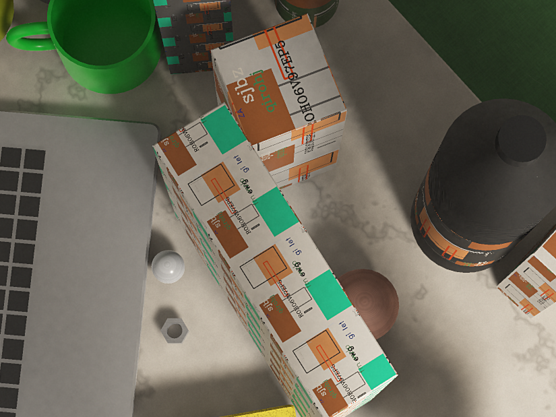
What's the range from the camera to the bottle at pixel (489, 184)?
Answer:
The bottle at pixel (489, 184) sits about 1099 millimetres away.
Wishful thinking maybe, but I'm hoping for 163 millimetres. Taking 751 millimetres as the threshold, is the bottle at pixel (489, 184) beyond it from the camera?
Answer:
yes
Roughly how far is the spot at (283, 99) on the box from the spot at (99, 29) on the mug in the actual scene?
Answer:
Looks like 275 millimetres.
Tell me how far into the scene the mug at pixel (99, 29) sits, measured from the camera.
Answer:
Approximately 1385 millimetres.
